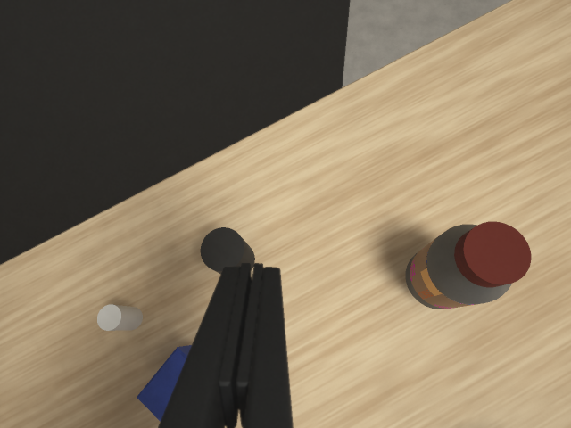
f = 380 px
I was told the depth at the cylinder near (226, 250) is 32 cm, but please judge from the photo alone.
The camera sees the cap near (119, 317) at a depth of 24.7 cm.
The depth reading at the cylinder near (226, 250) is 24.3 cm.
